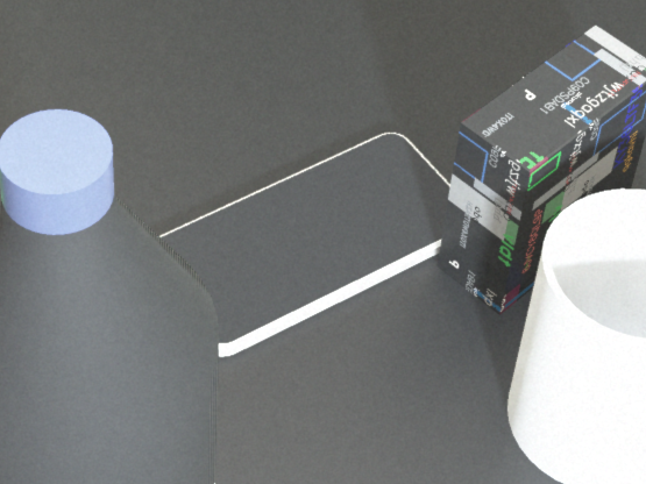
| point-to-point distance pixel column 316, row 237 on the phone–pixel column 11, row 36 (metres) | 0.205 |
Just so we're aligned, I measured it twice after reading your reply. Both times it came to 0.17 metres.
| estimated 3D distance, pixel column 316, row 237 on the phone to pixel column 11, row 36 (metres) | 0.17 |
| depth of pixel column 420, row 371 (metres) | 0.691 |
